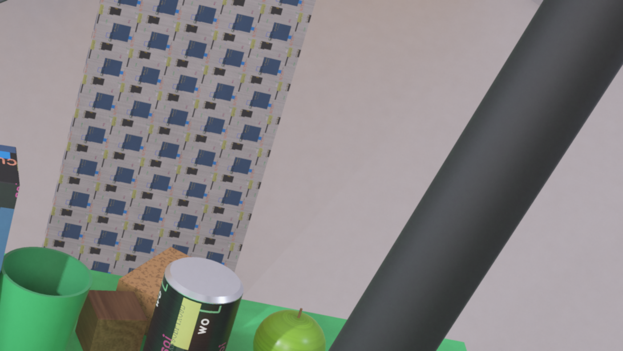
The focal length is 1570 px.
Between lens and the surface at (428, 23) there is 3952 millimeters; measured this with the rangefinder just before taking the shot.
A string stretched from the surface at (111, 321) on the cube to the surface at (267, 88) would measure 1160 millimeters.
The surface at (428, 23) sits 3952 millimeters from the camera.
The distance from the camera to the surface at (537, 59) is 763 millimeters.
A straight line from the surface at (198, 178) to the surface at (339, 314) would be 389 millimeters long.
